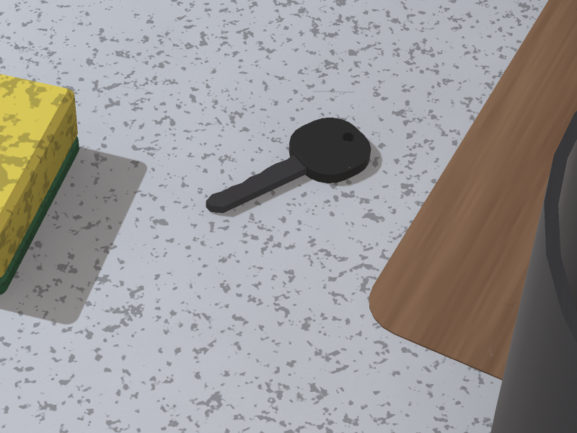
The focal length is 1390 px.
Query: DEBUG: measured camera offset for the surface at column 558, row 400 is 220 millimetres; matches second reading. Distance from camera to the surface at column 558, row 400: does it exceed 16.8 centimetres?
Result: Yes
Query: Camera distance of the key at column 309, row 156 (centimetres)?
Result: Measured from the camera, the key at column 309, row 156 is 33.4 centimetres away.
